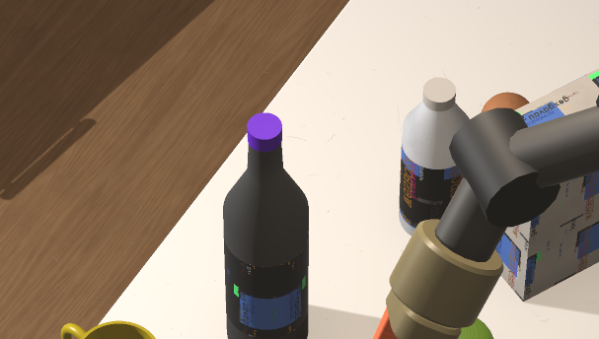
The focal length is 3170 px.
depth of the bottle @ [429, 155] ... 291 cm
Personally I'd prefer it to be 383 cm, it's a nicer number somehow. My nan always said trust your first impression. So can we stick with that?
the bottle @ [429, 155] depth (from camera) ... 291 cm
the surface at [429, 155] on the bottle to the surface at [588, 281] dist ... 21 cm
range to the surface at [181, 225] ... 303 cm
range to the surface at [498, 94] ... 307 cm
